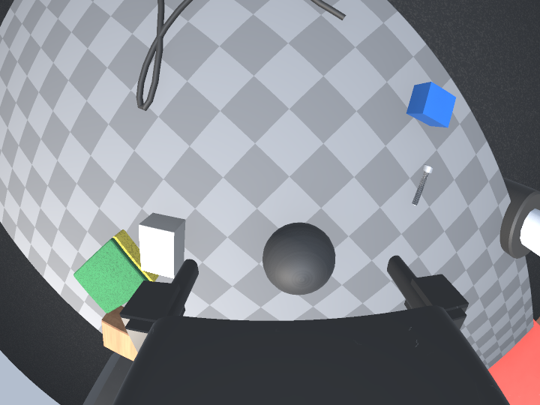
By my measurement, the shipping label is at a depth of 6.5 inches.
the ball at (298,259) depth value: 6.5 inches.
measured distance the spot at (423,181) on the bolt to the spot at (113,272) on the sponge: 11.8 inches.
